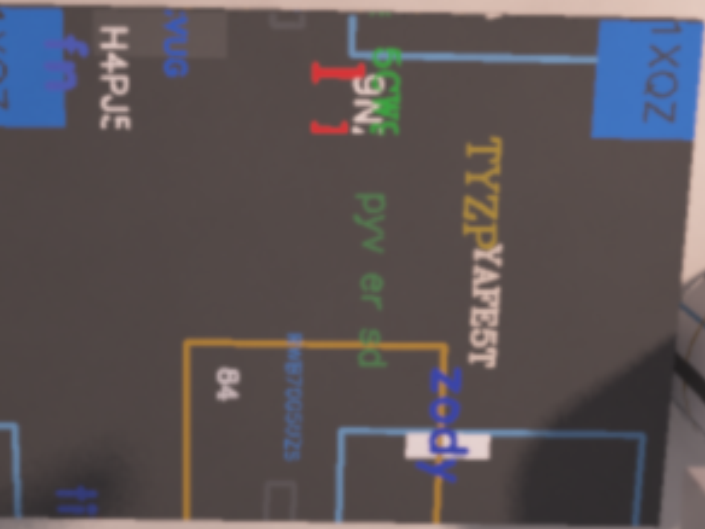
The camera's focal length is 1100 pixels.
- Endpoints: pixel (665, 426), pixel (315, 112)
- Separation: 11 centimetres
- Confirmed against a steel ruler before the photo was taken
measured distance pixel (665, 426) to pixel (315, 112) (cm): 11
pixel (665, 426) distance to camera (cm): 26.1
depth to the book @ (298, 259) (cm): 24.8
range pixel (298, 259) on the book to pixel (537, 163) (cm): 5.7
